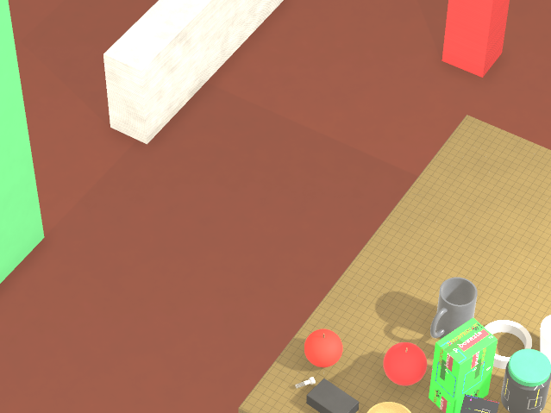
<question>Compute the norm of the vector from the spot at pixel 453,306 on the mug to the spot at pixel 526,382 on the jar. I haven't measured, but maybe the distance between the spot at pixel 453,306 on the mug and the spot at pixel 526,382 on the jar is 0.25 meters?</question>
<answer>About 0.2 meters</answer>
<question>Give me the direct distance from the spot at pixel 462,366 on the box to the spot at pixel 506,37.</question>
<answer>About 2.32 meters</answer>
